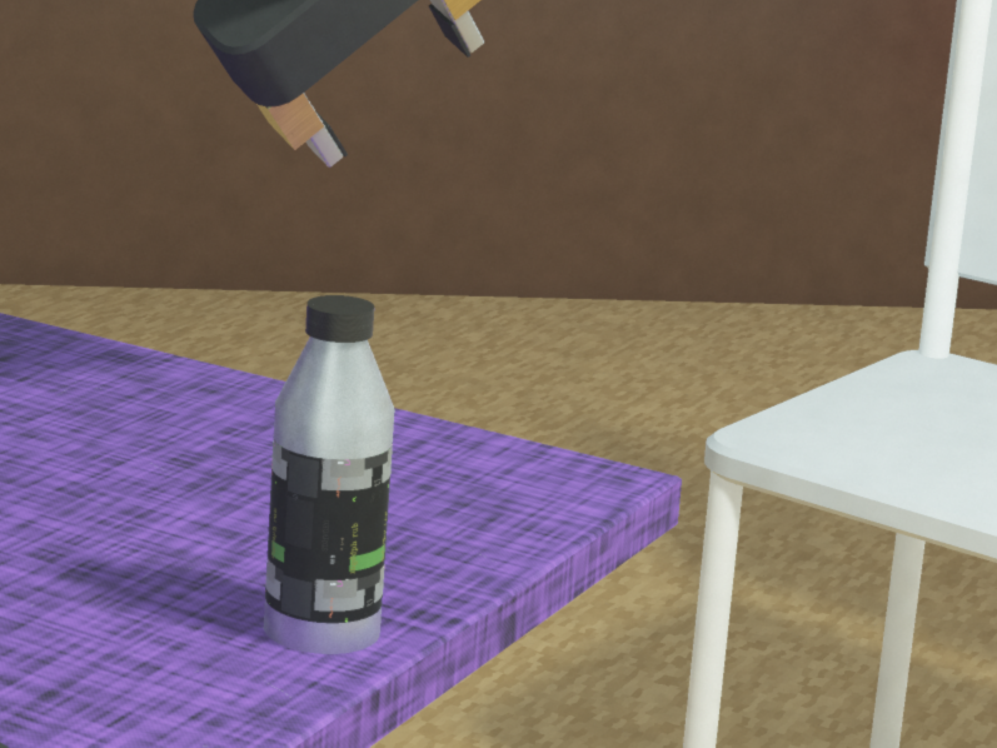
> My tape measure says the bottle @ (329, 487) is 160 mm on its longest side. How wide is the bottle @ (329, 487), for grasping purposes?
About 52 mm
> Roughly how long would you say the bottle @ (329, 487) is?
160 mm
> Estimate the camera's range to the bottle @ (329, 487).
About 1077 mm
